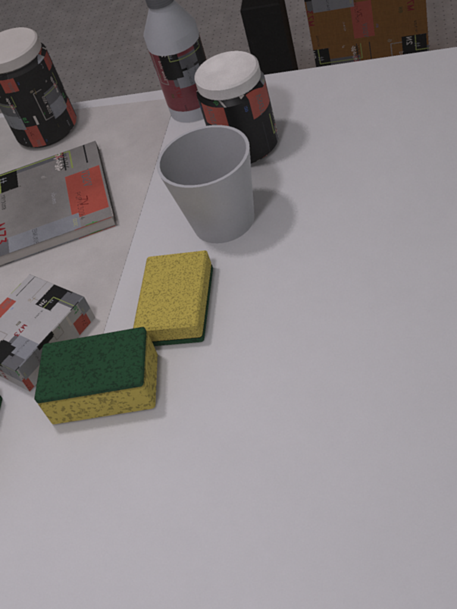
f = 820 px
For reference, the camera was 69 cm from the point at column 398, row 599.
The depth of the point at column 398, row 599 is 69 cm.
